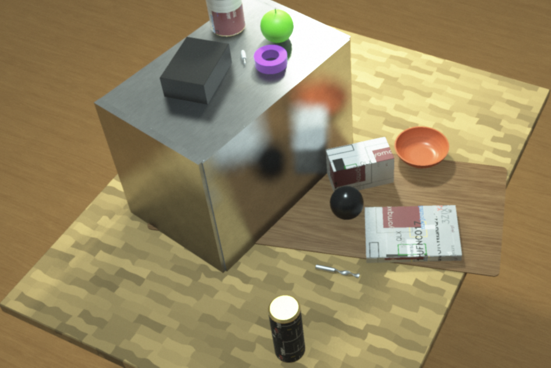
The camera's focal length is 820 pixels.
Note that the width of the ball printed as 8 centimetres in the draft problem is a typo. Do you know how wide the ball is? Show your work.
Depth ≈ 158.1 cm
Edge pixels: (329, 202), (363, 202)
Size in pixels = 363 - 329 = 34 px
Real size = depth × size in pixels / focal length = 158.1 × 34 / 820 = 6.6 cm
